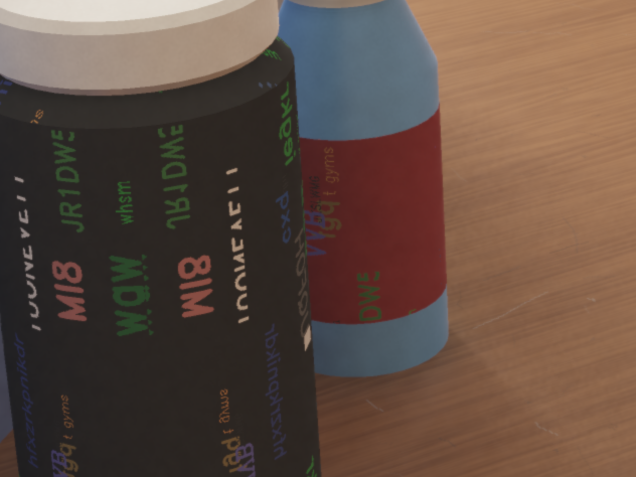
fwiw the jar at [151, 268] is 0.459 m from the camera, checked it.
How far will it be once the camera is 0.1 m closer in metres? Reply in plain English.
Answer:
It works out to 0.359 m.
